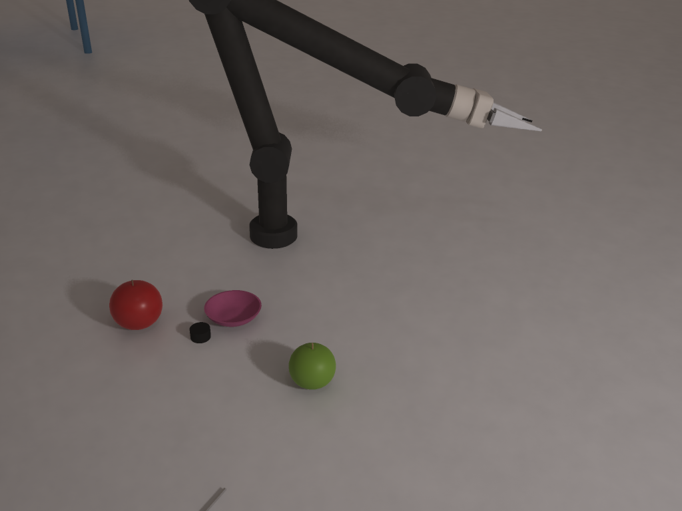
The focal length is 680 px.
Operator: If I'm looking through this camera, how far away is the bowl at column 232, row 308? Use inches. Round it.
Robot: Approx. 46in.
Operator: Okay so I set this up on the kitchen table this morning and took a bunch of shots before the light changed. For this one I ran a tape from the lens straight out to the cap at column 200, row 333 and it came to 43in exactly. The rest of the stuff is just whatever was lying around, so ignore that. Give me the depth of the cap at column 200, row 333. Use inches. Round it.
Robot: 43in.
